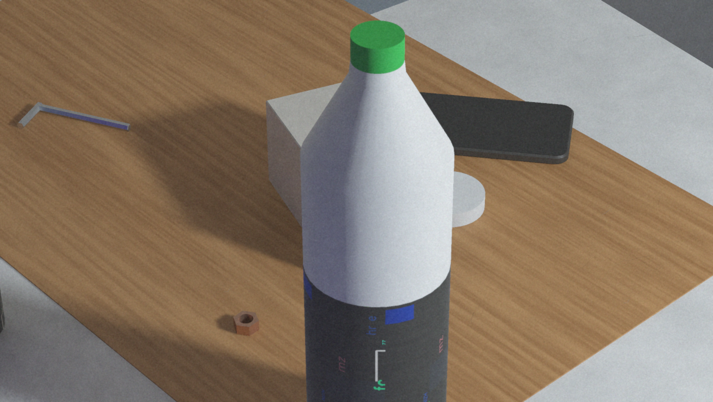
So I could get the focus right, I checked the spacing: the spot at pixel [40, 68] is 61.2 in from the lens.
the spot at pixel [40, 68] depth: 61.2 in
